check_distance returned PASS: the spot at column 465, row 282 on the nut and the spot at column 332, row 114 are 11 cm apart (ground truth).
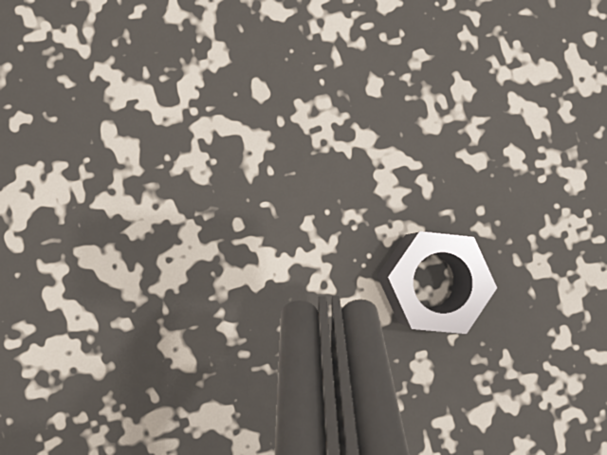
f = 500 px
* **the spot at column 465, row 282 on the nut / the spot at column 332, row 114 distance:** 11 cm
